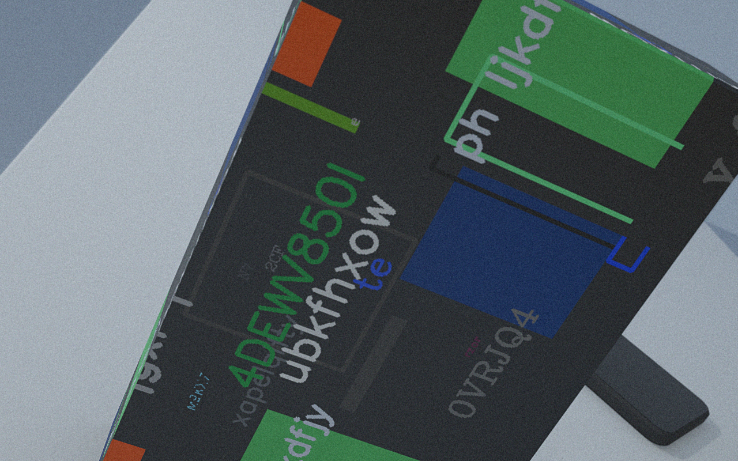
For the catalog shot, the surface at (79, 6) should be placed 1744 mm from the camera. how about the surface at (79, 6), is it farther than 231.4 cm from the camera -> yes
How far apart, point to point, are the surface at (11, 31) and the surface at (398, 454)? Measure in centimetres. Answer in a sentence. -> A straight line from the surface at (11, 31) to the surface at (398, 454) would be 307.5 cm long.
